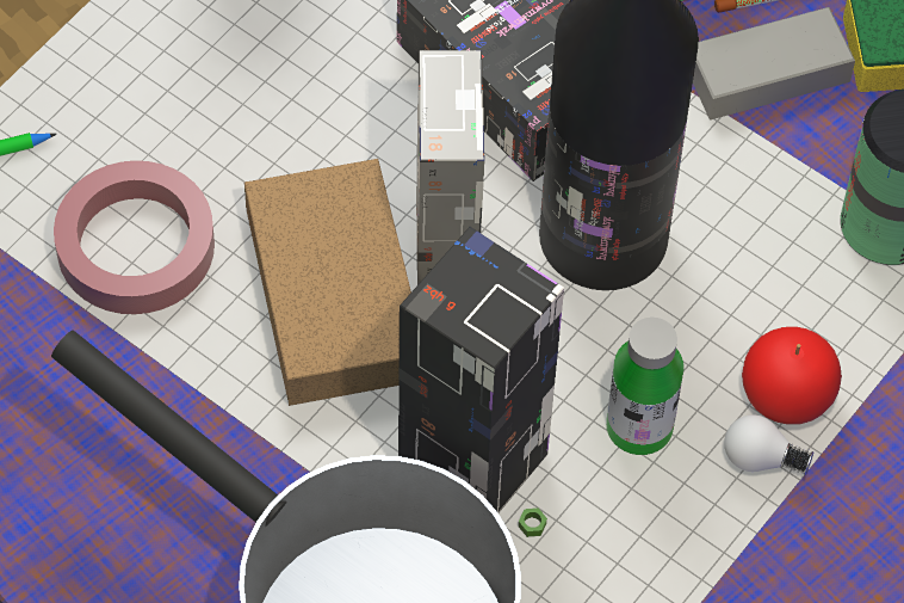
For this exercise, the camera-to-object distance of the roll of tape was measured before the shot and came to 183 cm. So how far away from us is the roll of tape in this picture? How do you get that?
Depth ≈ 183.0 cm, as given
So the depth is 183.0 cm.
